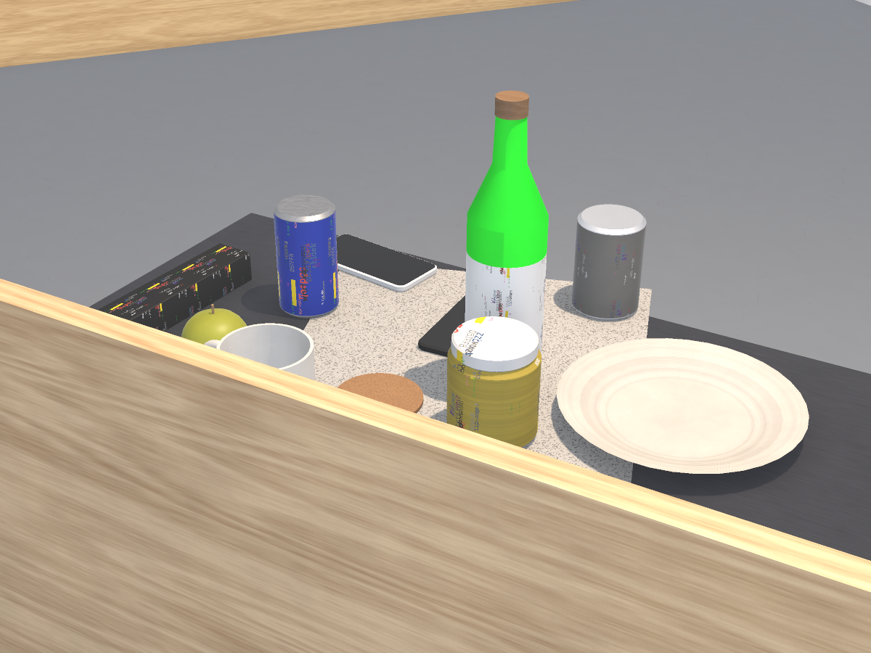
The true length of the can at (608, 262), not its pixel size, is 0.126 m.
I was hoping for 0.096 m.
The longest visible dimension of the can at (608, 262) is 0.126 m.
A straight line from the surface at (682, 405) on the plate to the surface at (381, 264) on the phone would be 0.424 m long.
